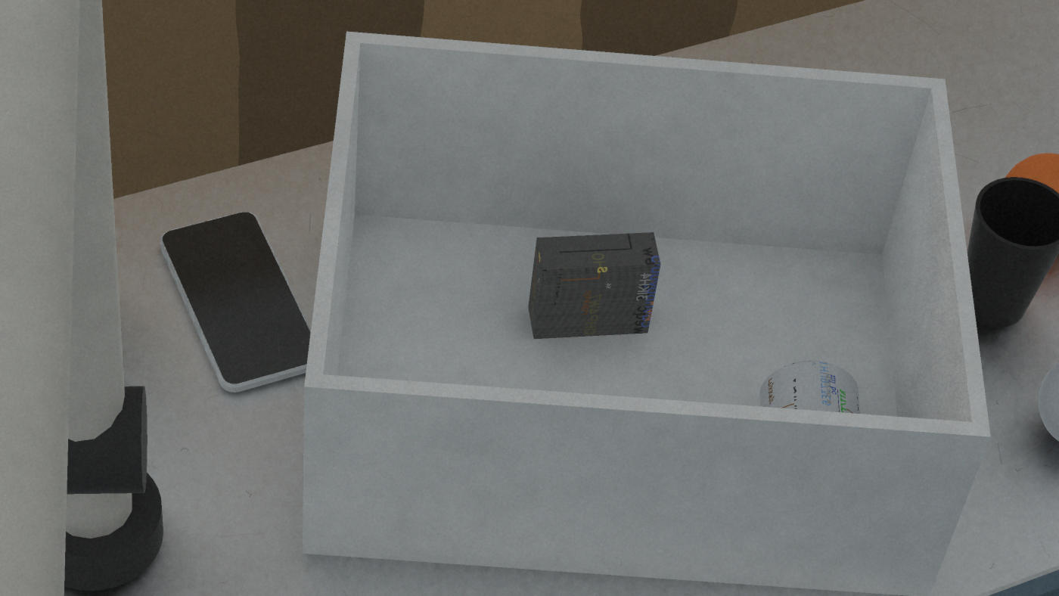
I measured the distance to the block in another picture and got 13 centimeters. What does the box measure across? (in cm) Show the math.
Depth ≈ 154.7 cm
Edges: (530, 288), (656, 282)
Size in the image = √((656 - 530)² + (288 - 282)²) = 126 px
Focal length ≈ 2300 px
Physical size = depth × size in the image / focal length = 154.7 × 126 / 2300 = 8.5 cm
